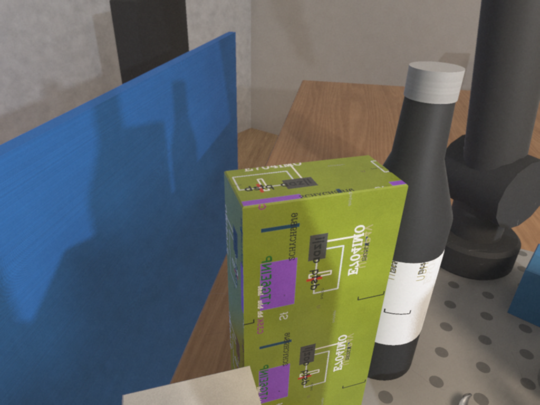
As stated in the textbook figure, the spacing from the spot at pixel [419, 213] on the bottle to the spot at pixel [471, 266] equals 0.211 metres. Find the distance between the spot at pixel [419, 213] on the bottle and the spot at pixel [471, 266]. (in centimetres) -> 21.1cm.
